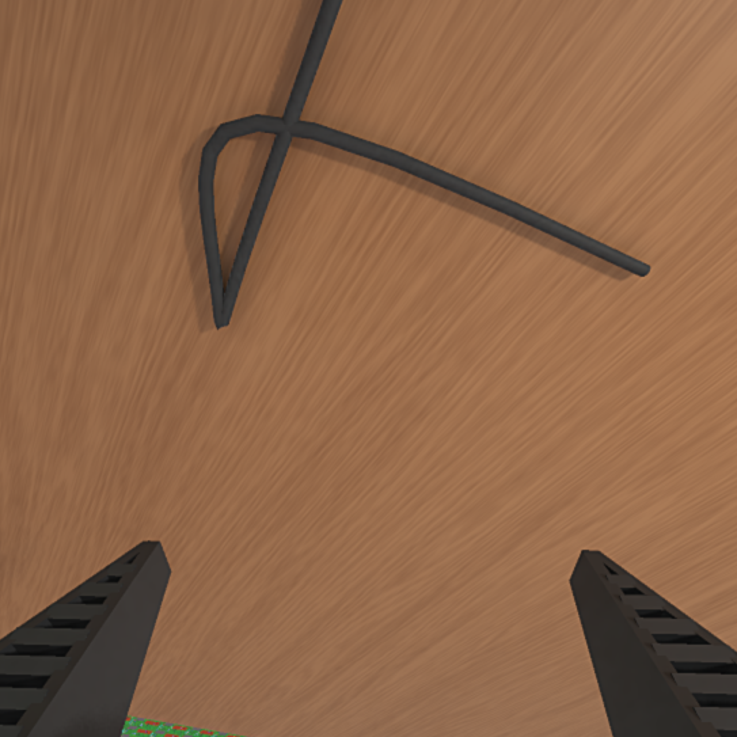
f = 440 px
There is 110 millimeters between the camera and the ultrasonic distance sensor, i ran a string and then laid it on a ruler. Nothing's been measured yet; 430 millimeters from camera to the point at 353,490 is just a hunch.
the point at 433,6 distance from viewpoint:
139 millimeters
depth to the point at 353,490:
276 millimeters
